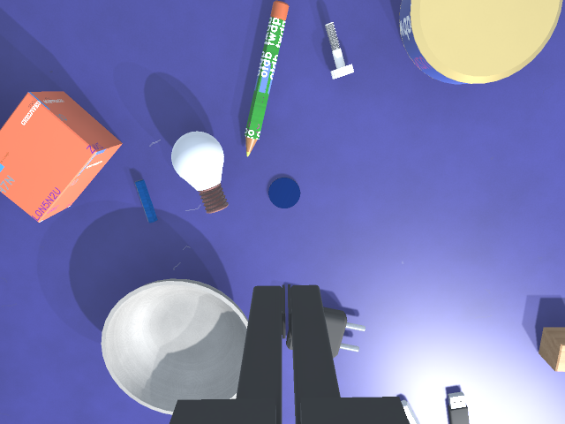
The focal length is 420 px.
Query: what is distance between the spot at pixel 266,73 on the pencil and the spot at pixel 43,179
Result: 15.6 cm
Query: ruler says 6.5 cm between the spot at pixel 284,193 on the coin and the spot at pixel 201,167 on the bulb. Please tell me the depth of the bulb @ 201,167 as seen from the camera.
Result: 26.3 cm
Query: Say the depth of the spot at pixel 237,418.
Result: 8.2 cm
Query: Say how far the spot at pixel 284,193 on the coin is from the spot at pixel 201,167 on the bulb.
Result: 6.5 cm
